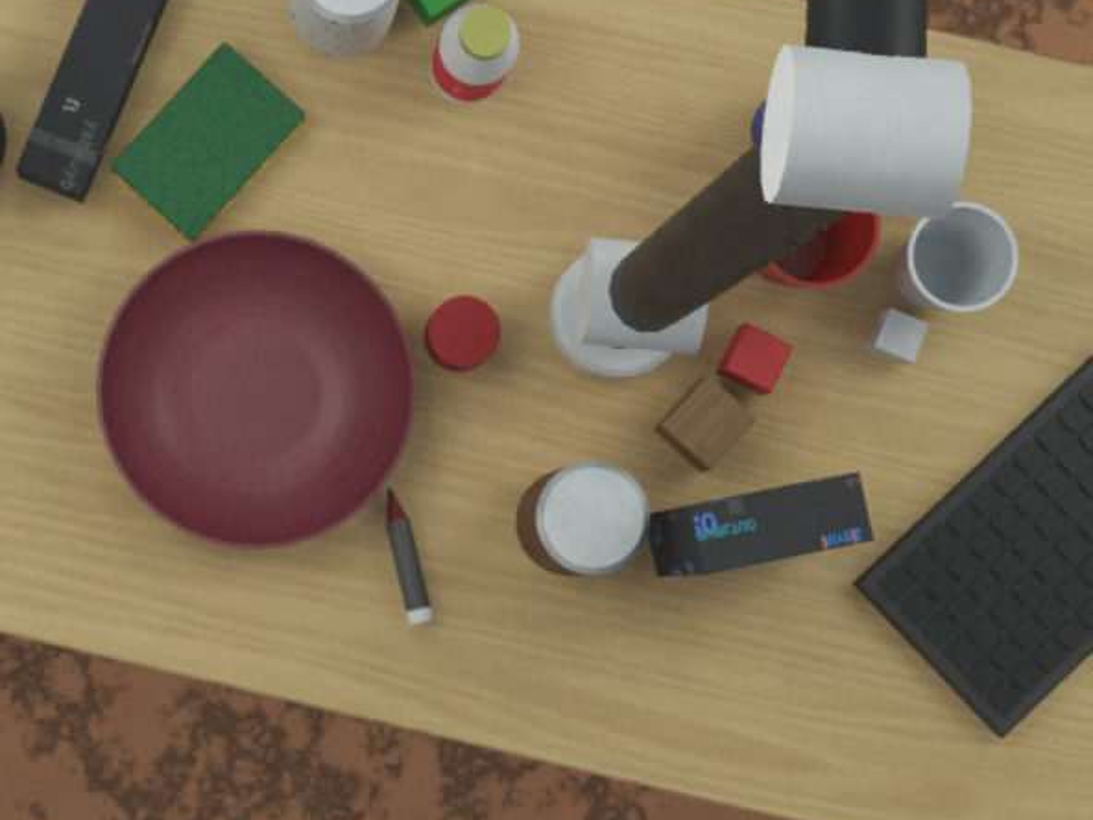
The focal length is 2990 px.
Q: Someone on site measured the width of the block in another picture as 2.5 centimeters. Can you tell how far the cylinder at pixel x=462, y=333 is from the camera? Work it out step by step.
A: Actual span ~ 4.6 cm
Edge pixels: (434, 361), (488, 307)
Span in pixels = sqrt((488 - 434)**2 + (361 - 307)**2) = 76 px
Distance = focal length * actual span / span in pixels = 2990 * 4.6 / 76 = 181.0 cm
